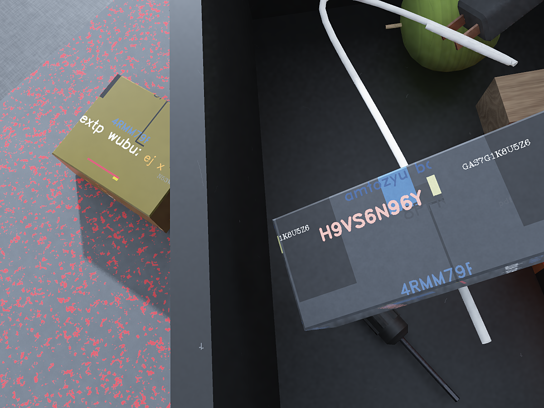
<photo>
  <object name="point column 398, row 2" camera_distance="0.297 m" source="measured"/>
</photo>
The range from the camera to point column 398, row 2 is 0.297 m.
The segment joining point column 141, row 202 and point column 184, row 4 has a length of 0.116 m.
